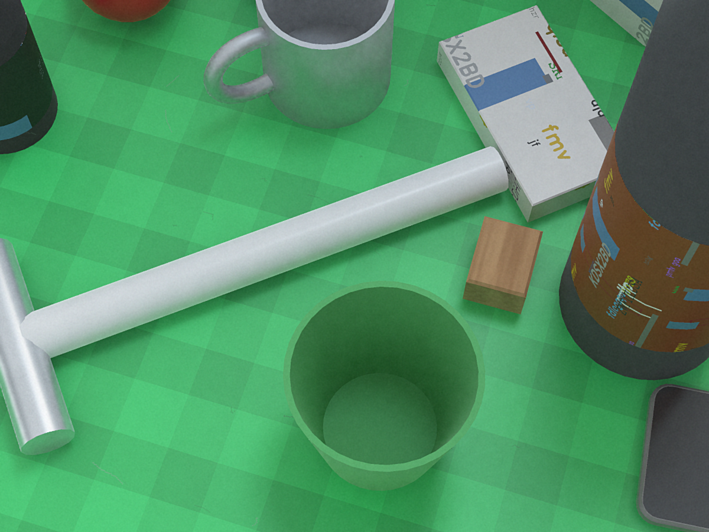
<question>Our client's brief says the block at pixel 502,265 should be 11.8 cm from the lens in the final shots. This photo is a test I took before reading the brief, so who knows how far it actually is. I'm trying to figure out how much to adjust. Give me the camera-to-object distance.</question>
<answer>65.7 cm.</answer>
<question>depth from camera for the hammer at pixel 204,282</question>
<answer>65.4 cm.</answer>
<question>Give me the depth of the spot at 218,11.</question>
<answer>75.1 cm.</answer>
